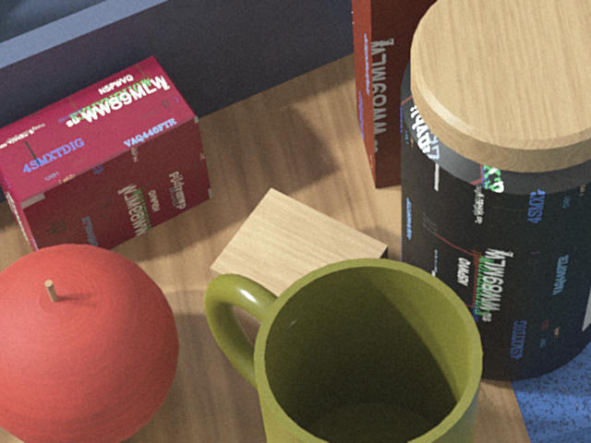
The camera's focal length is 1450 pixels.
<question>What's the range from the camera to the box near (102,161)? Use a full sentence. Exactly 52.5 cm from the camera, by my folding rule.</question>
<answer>The box near (102,161) sits 52.5 cm from the camera.</answer>
